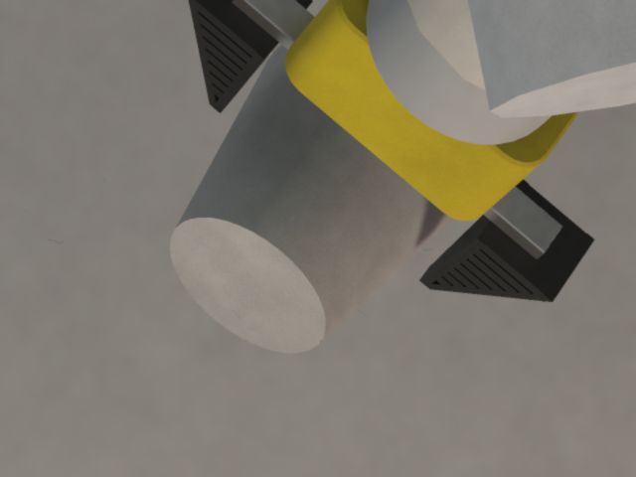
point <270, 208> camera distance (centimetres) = 77
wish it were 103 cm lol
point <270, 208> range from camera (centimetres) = 77
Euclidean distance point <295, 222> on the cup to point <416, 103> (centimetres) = 10
